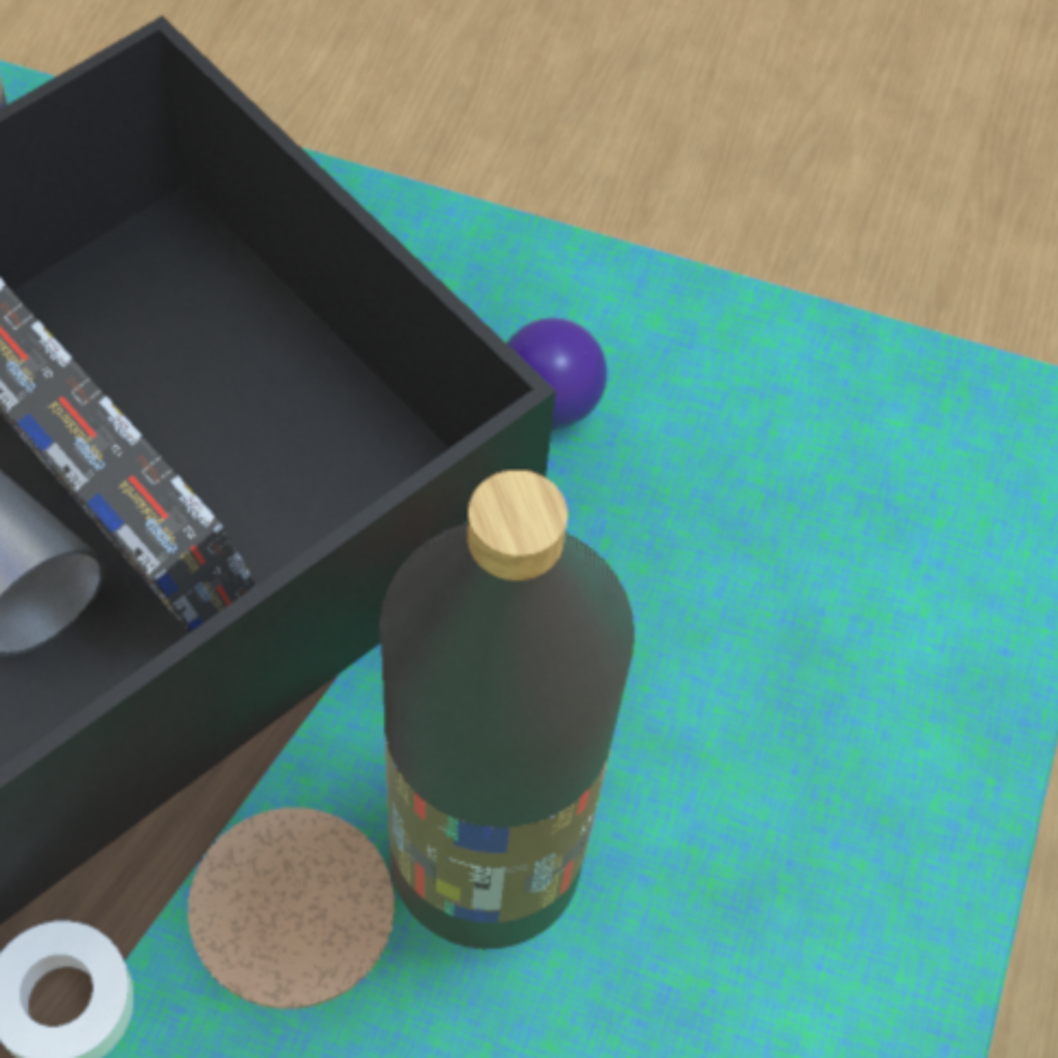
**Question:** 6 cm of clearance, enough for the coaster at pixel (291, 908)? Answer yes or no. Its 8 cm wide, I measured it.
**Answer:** no

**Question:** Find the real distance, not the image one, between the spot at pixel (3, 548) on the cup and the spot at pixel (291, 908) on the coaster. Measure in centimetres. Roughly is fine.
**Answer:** 18 cm

